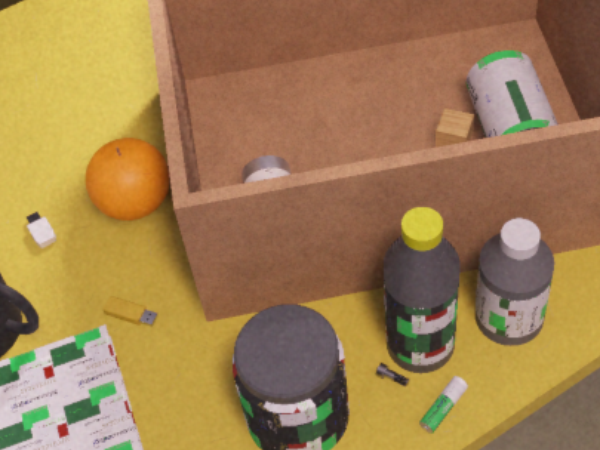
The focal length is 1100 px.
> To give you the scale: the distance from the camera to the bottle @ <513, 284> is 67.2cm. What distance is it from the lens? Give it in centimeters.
67.2cm
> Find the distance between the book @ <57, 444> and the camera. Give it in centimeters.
69.7cm
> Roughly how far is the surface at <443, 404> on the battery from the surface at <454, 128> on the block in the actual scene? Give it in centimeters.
21.6cm
